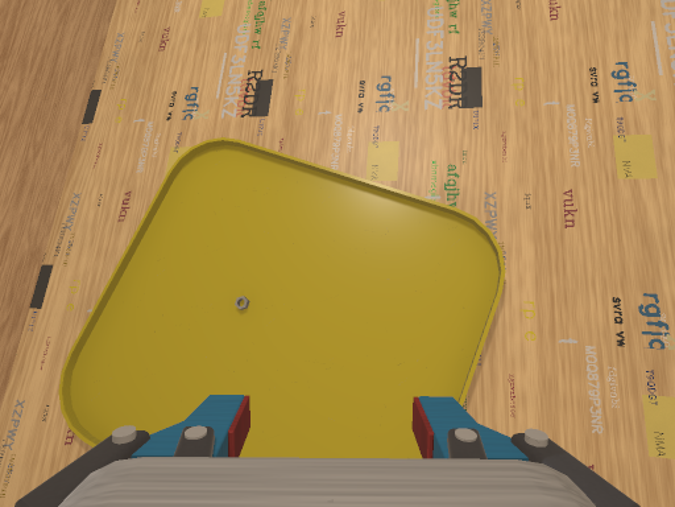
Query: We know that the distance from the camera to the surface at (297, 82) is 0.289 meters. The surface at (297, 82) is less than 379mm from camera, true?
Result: Yes.
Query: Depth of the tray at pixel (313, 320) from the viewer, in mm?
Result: 237mm.
